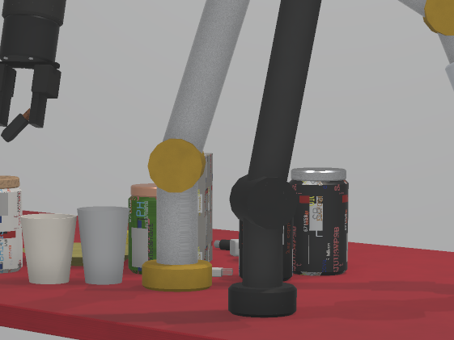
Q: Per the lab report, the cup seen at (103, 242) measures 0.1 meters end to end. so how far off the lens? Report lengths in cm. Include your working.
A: Real span = 10.0 cm (as stated)
Endpoints: (103, 206), (103, 283)
Span in the image = 283 - 206 = 77 px
Focal length: about 1740 px
Depth = focal length * real span / span in the image = 1740 * 10.0 / 77 = 226.0 cm
